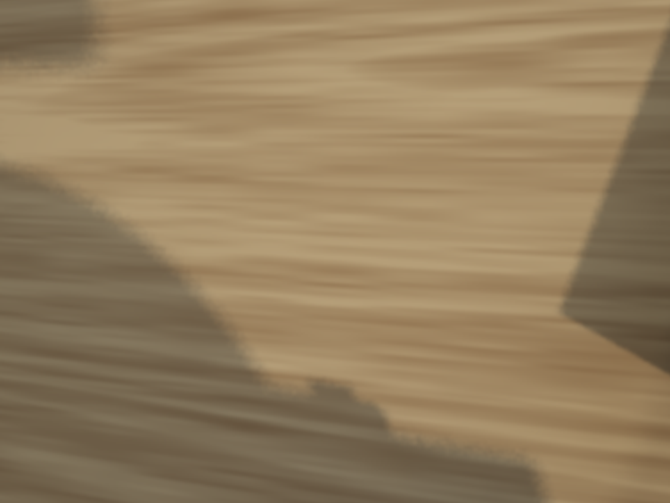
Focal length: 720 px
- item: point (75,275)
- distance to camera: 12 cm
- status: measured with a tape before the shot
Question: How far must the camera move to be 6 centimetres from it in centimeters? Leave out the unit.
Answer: 6

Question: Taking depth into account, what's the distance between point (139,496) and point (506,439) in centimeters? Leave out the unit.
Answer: 5.5

